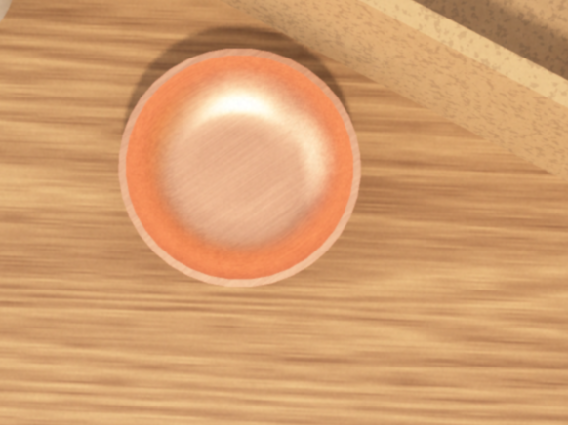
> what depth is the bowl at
Roughly 41.5 centimeters.
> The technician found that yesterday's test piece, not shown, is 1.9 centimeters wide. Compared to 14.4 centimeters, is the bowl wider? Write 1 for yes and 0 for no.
0
